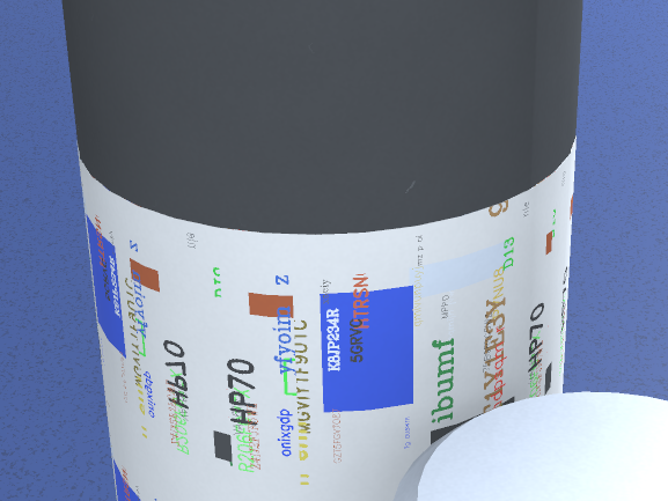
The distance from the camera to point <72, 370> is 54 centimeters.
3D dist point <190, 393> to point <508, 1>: 9.6 centimeters
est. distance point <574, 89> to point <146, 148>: 8.4 centimeters
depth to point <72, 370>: 54 centimeters
